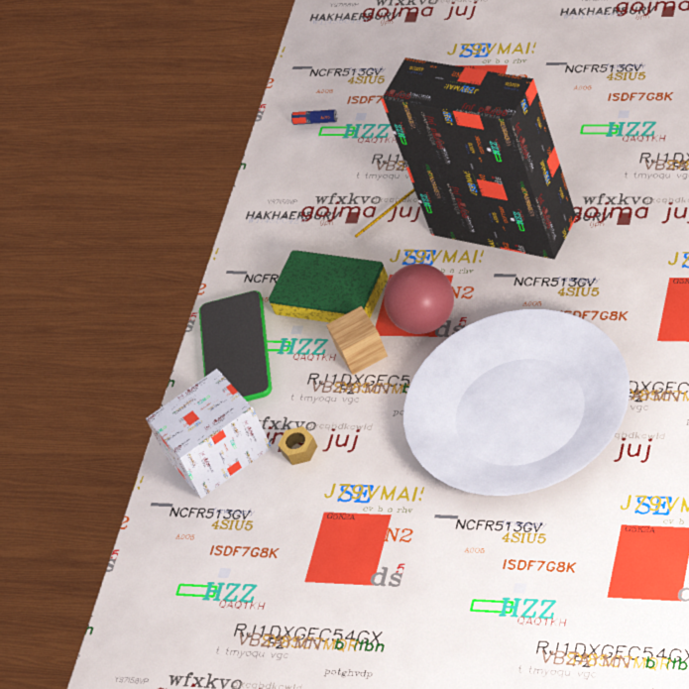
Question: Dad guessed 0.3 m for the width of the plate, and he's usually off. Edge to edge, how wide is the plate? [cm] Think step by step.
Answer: Depth ≈ 267.5 cm
Edge pixels: (410, 447), (621, 357)
Size in the image = sqrt((621 - 410)^2 + (447 - 357)^2) = 229 px
Focal length ≈ 2730 px
Actual size = depth * size in the image / focal length = 267.5 * 229 / 2730 = 22.4 cm
